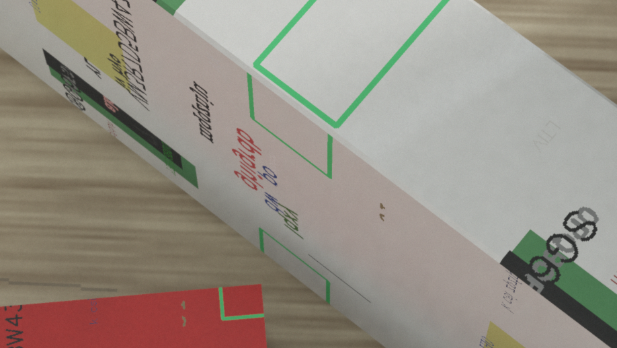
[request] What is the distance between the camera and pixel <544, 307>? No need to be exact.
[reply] about 15 in
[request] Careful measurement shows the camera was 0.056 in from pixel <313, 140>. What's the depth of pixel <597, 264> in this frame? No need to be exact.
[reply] about 15 in
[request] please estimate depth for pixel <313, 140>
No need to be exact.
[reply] I think there's been a mix-up: it looks like 16 in, not 0.056 in.
